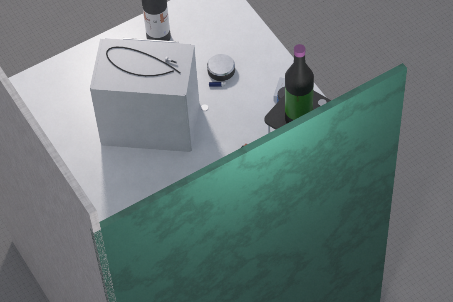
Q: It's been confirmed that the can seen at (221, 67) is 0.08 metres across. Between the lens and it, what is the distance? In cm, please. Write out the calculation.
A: Real size ≈ 8.0 cm (given)
Edge pixels: (207, 67), (234, 67)
Apparent size = 234 - 207 = 27 px
Focal length ≈ 1380 px
Depth = focal length × real size / apparent size = 1380 × 8.0 / 27 = 408.9 cm
